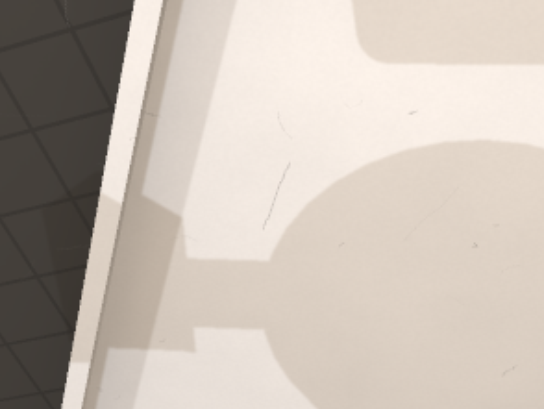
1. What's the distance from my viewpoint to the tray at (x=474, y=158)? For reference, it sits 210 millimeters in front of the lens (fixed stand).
210 millimeters.
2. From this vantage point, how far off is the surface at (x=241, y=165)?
217 millimeters.
